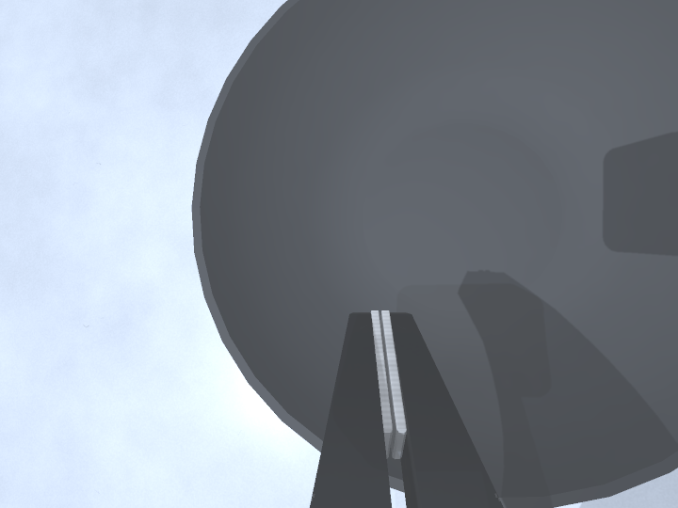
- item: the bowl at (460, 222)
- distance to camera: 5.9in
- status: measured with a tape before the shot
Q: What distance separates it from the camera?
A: 5.9in
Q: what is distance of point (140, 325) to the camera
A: 6.9in
